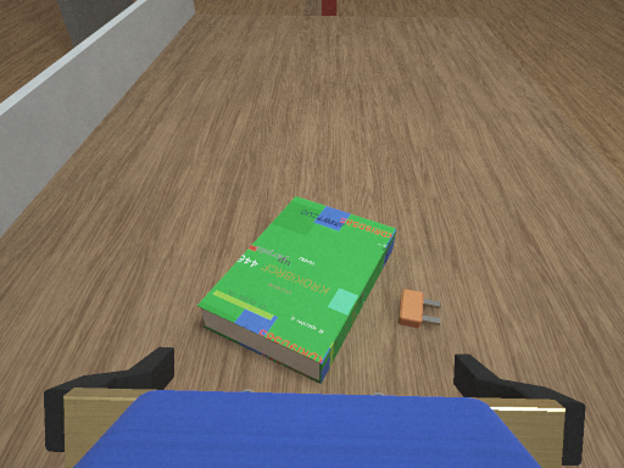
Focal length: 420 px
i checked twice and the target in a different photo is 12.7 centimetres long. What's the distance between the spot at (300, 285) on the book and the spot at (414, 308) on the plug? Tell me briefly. It comes to 12.1 centimetres.
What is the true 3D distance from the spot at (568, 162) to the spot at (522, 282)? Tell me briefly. Just about 30 centimetres.
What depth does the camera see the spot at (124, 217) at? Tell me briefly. Approximately 56.1 centimetres.
